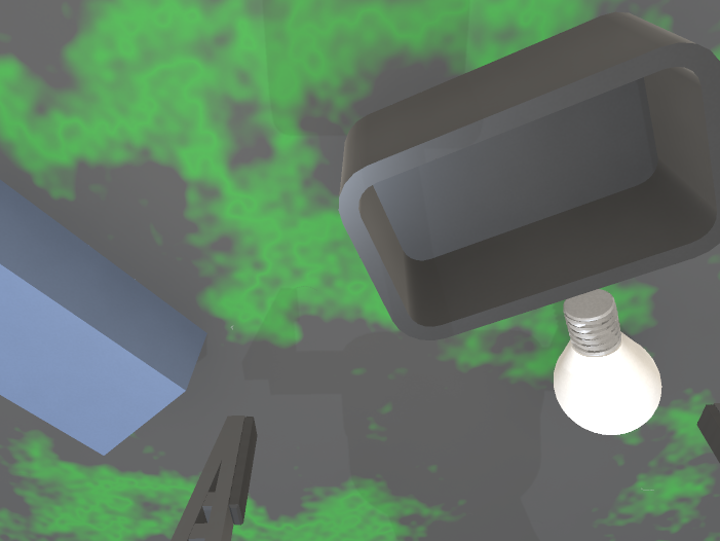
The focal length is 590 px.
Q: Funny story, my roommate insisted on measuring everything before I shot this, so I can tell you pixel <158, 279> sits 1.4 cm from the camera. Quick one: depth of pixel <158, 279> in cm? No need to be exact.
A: I think there's been a mix-up: it looks like 22 cm, not 1.4 cm.
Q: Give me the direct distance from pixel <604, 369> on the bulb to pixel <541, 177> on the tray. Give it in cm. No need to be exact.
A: approx. 7 cm
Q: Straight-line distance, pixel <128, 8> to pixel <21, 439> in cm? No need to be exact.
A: approx. 20 cm
